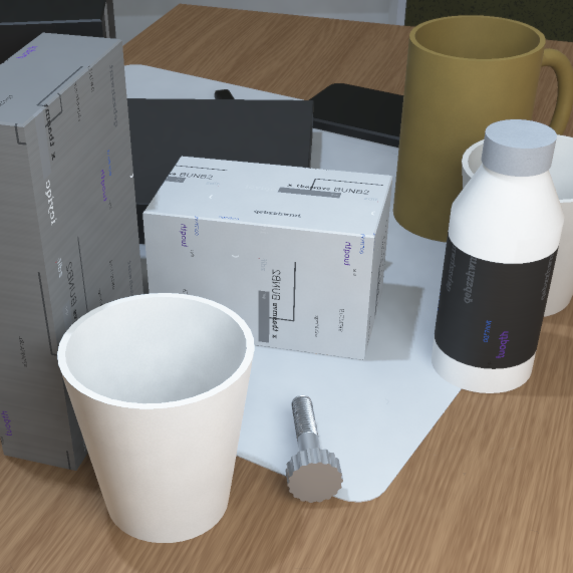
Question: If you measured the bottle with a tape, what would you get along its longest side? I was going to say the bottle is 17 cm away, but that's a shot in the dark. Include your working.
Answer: Depth: about 46.5 cm
Endpoints: (471, 391), (527, 120)
Apparent size = sqrt((527 - 471)^2 + (391 - 120)^2) = 277 px
Focal length: about 1000 px
Actual size = depth * apparent size / focal length = 46.5 * 277 / 1000 = 12.9 cm
